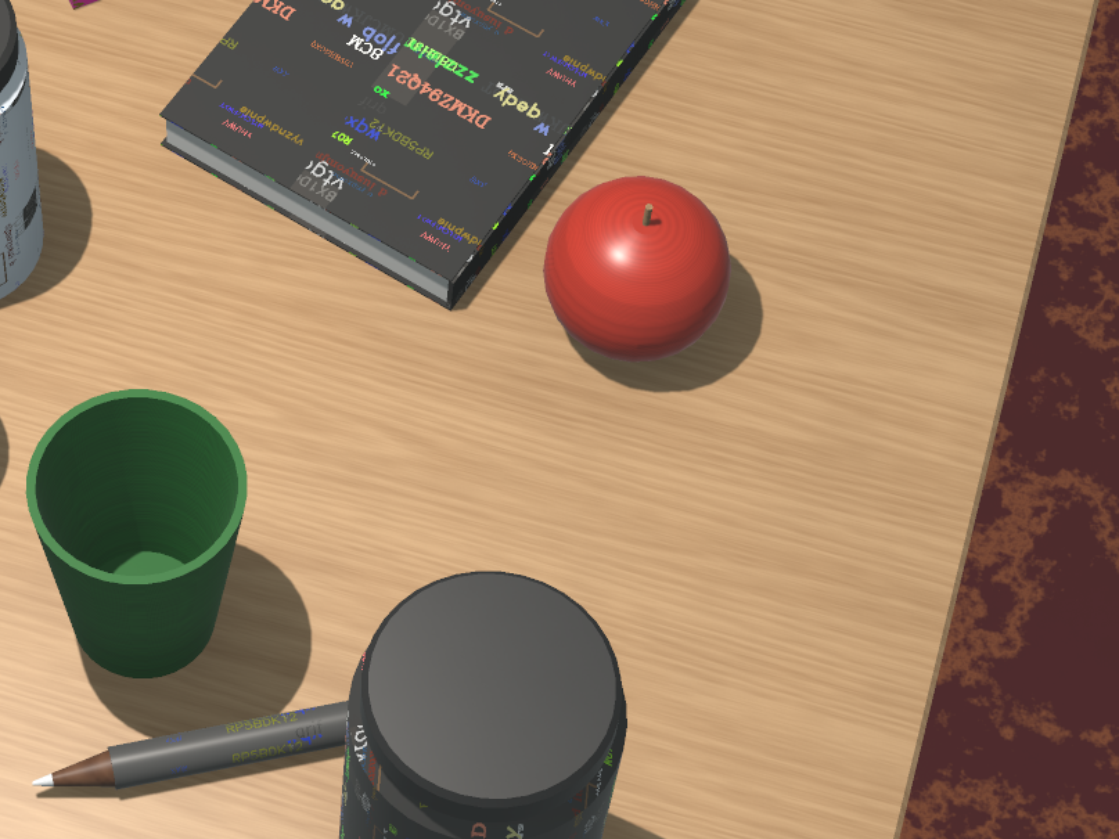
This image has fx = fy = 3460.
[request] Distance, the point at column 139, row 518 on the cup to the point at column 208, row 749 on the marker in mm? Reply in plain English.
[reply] Straight-line distance, the point at column 139, row 518 on the cup to the point at column 208, row 749 on the marker: 85 millimeters.
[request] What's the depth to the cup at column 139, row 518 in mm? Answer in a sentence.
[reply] Measured from the camera, the cup at column 139, row 518 is 1168 millimeters away.
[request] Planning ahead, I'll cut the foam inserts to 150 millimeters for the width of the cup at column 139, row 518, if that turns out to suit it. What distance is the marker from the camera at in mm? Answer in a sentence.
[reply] Relative to the camera, the marker sits at a depth of 1141 millimeters.
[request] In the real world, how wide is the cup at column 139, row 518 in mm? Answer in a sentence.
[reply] The cup at column 139, row 518 measures 67 millimeters across.
